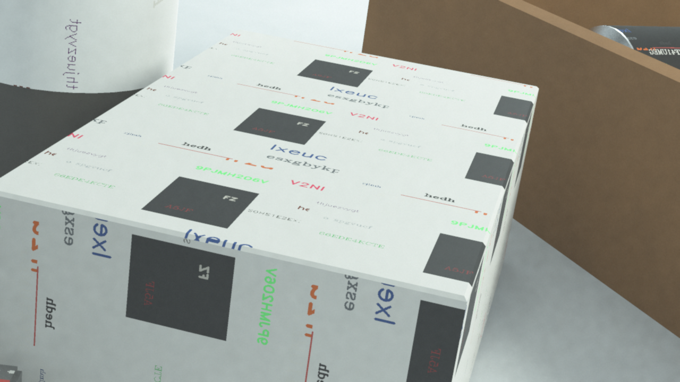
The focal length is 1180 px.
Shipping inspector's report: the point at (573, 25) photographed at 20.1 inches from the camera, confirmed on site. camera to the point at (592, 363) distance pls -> 16.4 inches from the camera.
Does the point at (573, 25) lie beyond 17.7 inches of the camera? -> Yes.
